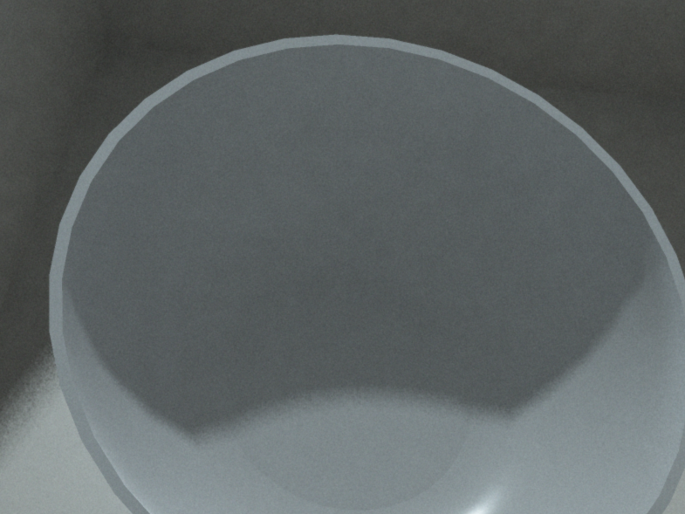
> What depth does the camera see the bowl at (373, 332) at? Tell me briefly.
About 532 millimeters.
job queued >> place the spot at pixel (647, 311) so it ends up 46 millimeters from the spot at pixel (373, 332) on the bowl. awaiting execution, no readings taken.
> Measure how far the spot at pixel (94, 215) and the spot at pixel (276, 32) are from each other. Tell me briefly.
Somewhere around 245 millimeters.
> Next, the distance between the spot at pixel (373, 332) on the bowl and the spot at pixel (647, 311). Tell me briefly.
72 millimeters
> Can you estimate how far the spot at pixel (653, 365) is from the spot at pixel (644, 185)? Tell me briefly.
~181 millimeters
